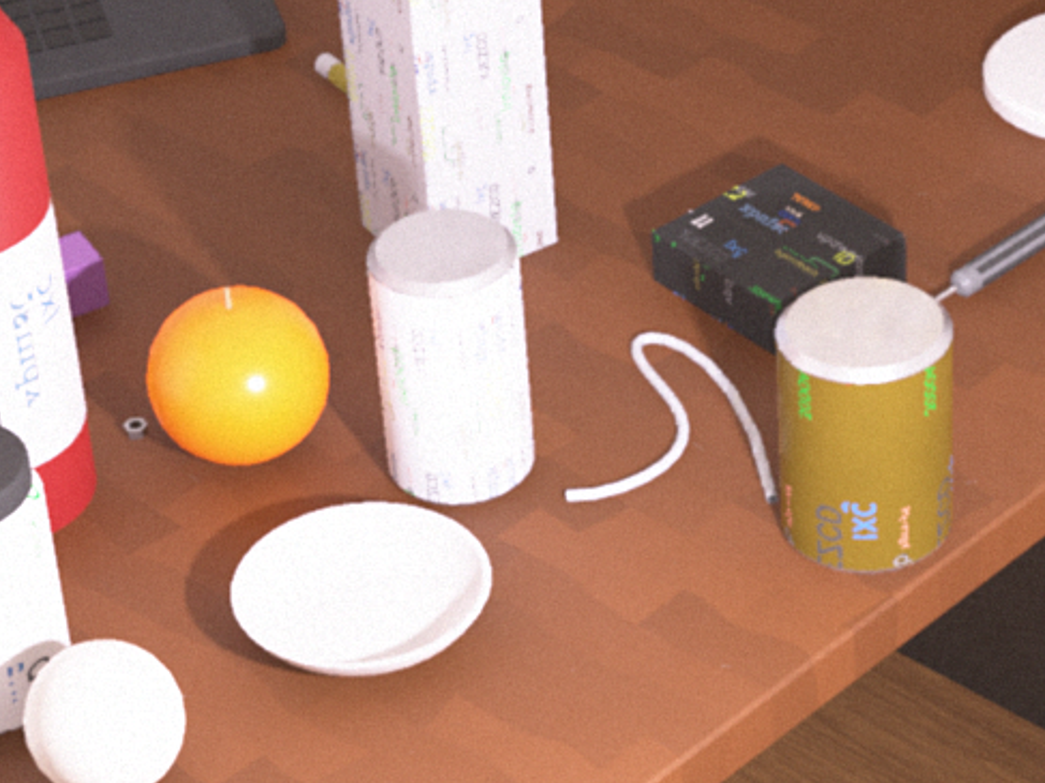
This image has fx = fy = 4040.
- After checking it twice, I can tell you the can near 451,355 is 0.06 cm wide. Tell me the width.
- I think there's been a mix-up: it looks like 0.06 m, not 0.06 cm.
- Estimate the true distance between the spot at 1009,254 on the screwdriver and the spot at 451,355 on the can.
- 0.31 m.
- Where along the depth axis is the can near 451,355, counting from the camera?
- 1.76 m.
